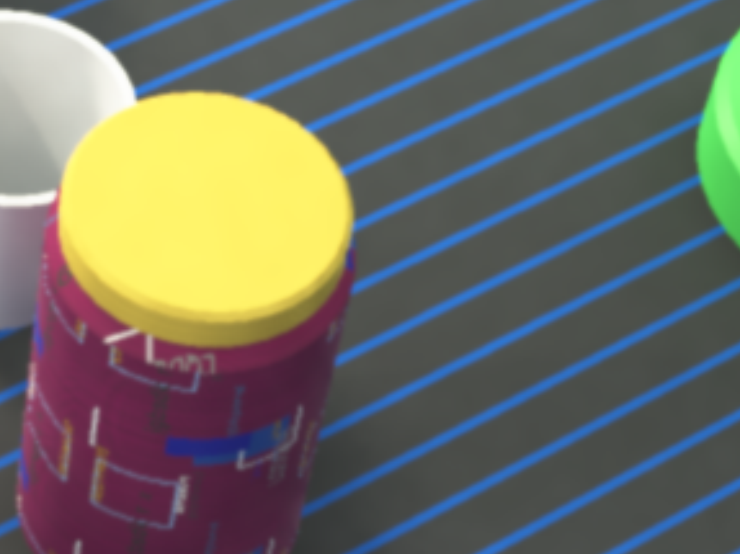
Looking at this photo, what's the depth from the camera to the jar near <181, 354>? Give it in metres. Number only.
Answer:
0.921
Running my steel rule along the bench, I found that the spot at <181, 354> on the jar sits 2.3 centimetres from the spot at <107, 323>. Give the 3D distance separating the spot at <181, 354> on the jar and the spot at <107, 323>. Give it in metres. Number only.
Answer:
0.023
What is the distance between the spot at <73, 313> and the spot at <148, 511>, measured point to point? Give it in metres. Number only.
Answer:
0.079
